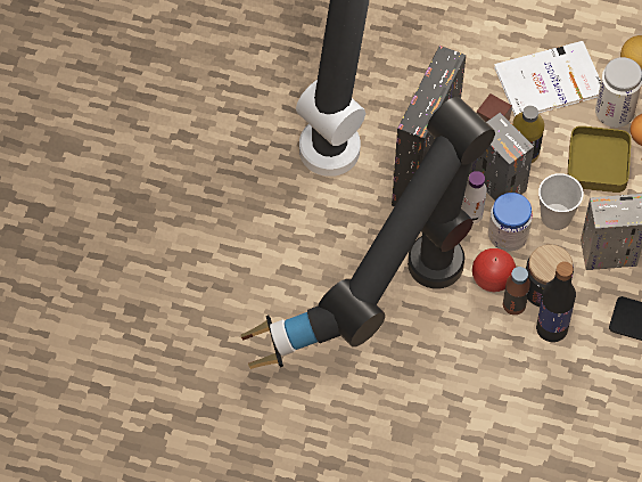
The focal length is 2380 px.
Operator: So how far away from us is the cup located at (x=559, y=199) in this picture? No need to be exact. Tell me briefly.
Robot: Depth: 4.6 m.
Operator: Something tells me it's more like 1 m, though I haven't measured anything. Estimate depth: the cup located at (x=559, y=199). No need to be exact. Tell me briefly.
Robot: Maybe 4.6 m.
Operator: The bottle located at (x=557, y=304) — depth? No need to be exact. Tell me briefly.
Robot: Somewhere near 4.3 m.
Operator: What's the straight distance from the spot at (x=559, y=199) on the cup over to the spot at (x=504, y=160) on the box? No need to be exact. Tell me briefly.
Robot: Roughly 0.2 m in a straight line.
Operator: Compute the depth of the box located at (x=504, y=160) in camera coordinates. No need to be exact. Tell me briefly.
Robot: 4.4 m.
